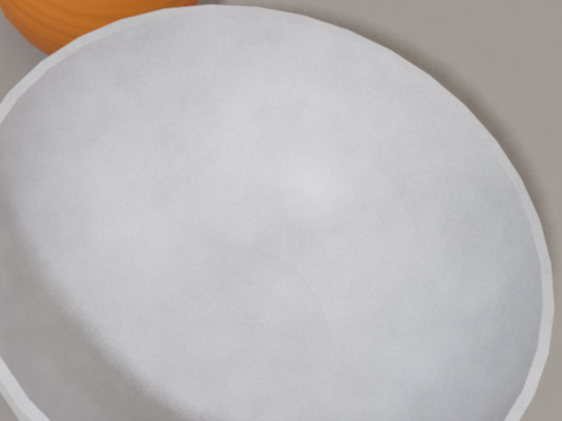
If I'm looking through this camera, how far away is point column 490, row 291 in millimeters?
368 mm
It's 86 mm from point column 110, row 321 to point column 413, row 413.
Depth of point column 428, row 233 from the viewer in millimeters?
385 mm
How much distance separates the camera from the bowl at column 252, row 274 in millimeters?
387 mm
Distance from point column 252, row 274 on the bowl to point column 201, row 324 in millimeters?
23 mm
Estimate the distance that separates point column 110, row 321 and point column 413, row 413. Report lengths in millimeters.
86 mm
